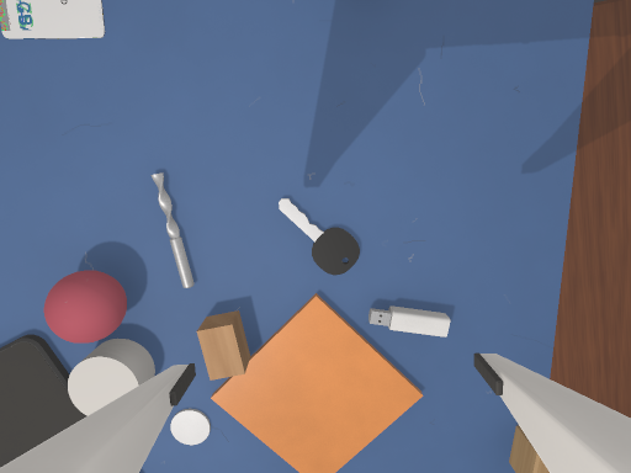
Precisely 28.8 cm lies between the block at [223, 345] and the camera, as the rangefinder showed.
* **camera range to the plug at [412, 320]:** 29.8 cm.
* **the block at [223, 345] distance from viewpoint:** 28.8 cm.
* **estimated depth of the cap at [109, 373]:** 28.8 cm.
